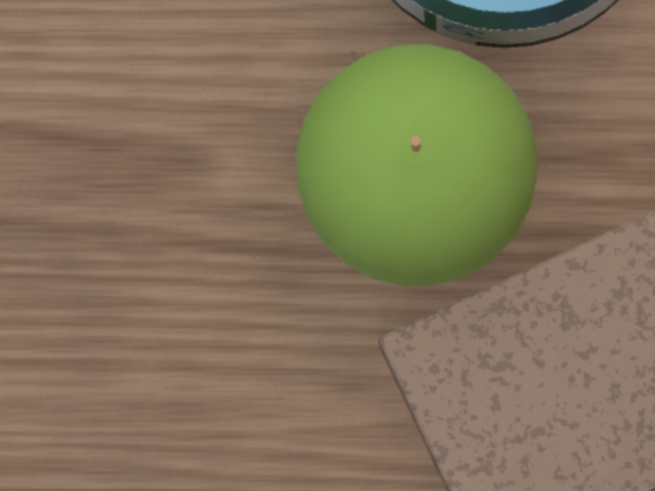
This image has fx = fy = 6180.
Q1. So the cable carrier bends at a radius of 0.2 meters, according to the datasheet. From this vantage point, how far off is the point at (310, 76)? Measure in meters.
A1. 1.66 meters

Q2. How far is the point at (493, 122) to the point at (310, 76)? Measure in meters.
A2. 0.07 meters

